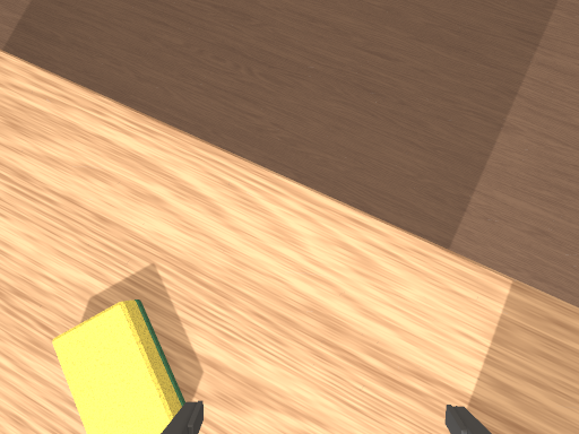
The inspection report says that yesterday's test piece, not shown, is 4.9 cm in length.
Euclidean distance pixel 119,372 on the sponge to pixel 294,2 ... 135 cm.
